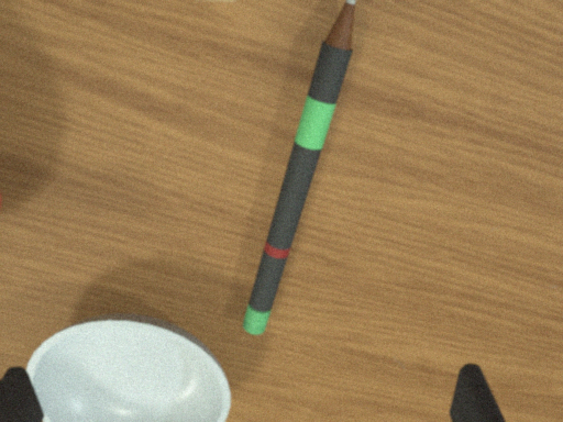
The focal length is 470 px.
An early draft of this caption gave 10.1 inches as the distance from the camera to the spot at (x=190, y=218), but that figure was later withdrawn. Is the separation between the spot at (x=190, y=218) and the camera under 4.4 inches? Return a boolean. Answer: false
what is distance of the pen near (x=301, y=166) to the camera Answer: approximately 6.1 inches
